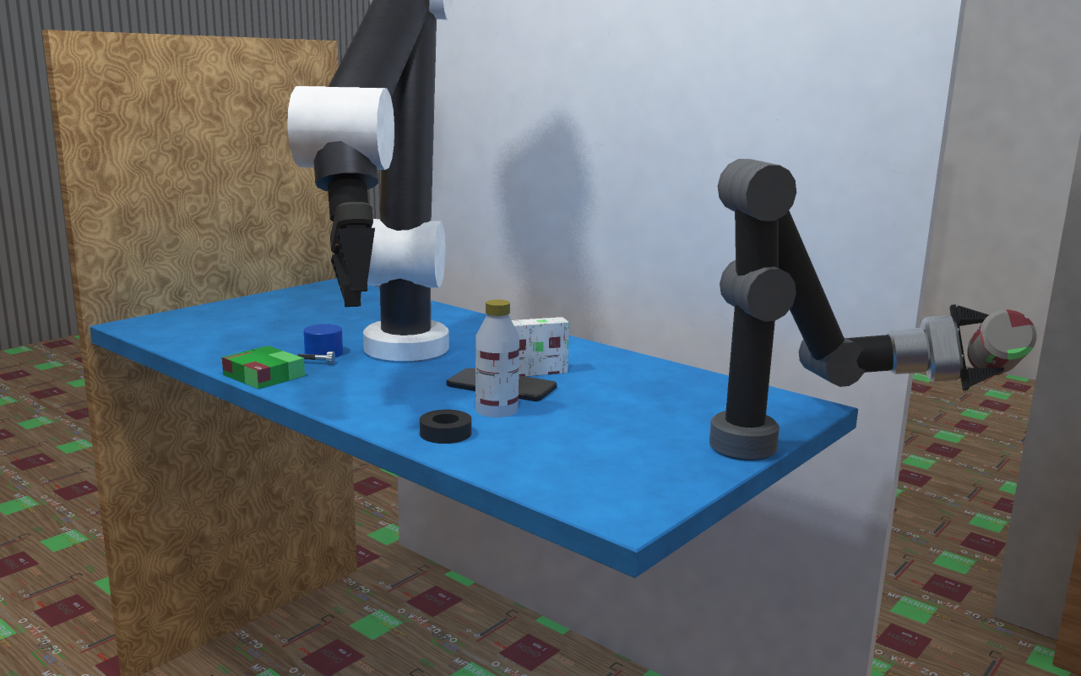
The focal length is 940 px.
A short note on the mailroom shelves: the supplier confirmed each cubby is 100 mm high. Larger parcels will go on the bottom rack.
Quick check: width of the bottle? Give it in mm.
Around 53 mm.
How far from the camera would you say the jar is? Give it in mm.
Around 1119 mm.
